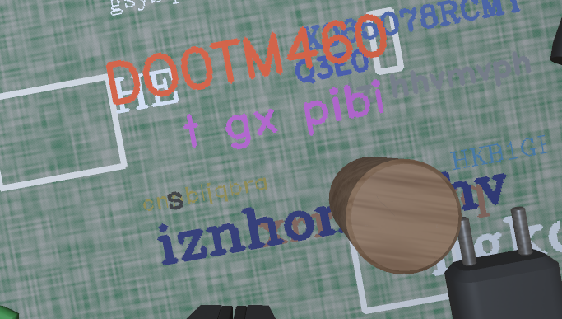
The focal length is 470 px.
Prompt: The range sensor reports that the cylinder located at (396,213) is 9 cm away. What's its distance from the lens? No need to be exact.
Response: I'll go with the given 9 cm.

